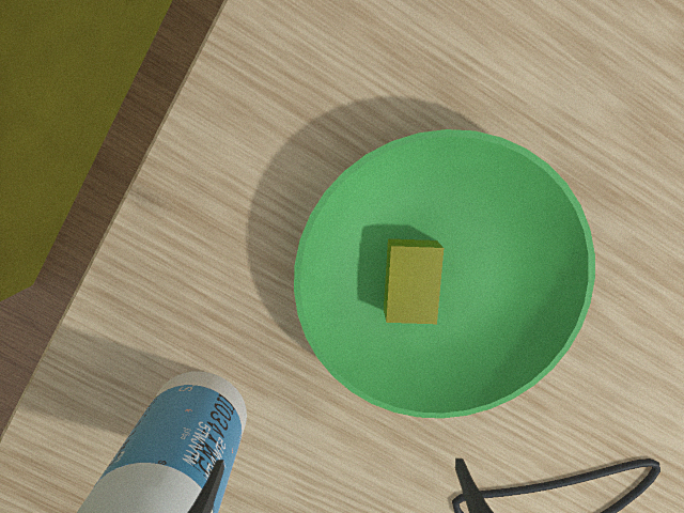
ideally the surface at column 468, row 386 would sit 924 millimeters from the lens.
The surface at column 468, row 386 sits 258 millimeters from the camera.
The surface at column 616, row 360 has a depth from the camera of 274 millimeters.
